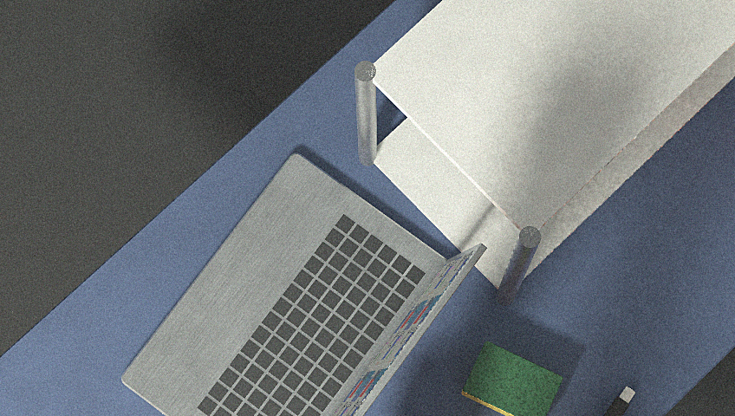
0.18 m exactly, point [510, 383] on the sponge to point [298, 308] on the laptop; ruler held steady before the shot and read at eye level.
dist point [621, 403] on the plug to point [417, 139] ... 0.27 m.
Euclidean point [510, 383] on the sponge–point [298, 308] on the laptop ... 0.18 m.
